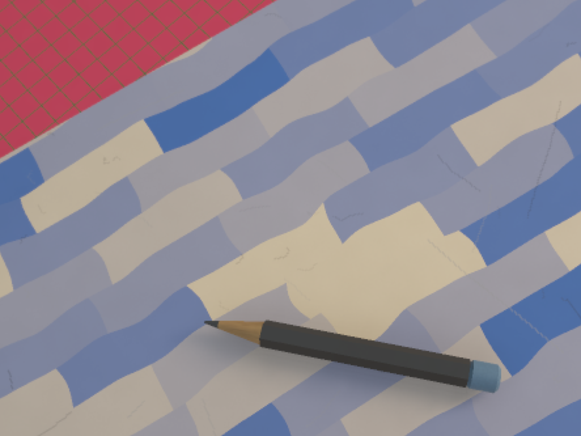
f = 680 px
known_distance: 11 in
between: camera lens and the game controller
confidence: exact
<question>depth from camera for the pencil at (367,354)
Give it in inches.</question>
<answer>8.2 in</answer>
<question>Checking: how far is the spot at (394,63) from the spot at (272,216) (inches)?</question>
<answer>2.9 in</answer>
